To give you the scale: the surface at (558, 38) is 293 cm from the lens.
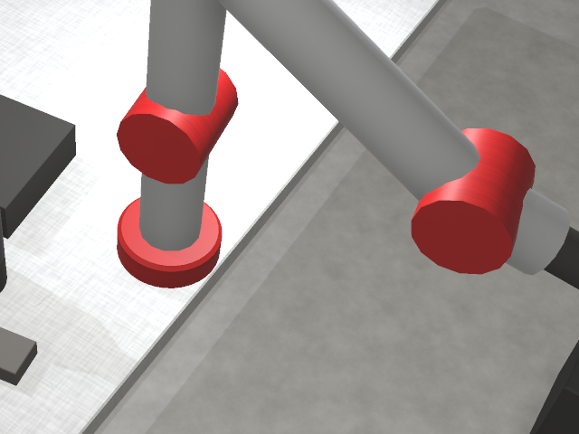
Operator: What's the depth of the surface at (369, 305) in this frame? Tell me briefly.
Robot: 225.6 cm from the camera.
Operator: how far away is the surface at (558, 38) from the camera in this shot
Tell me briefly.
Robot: That's 293 cm.
